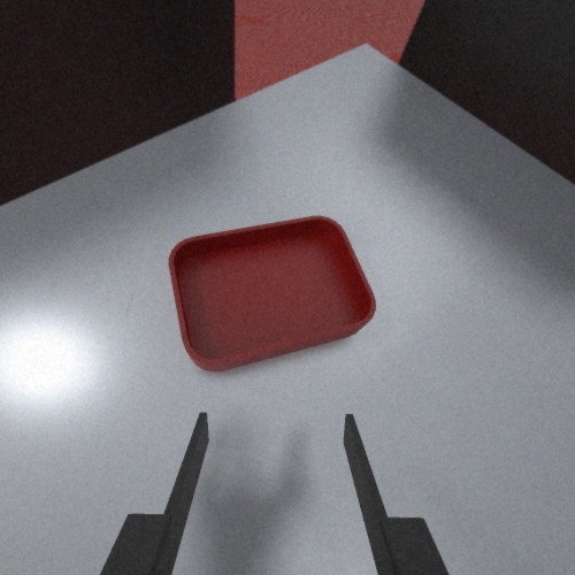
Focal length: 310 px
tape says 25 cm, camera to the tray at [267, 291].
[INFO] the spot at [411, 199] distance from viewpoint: 32.3 cm
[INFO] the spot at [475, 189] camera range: 34.4 cm
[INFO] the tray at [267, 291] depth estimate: 25 cm
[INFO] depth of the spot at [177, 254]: 23.4 cm
